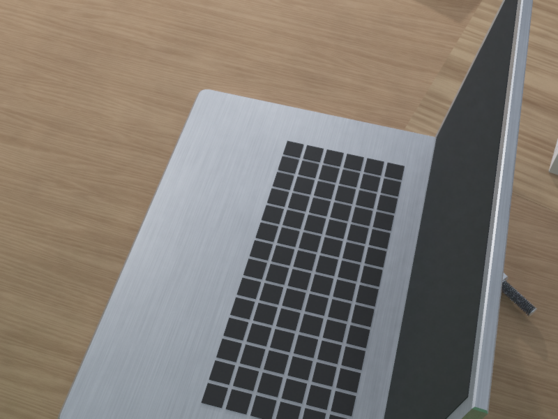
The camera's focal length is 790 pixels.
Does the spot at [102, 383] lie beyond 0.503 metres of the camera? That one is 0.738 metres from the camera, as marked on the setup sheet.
yes
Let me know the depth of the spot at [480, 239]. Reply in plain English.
Depth: 0.556 metres.
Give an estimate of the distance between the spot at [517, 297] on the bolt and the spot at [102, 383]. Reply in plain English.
Straight line: 0.42 metres.
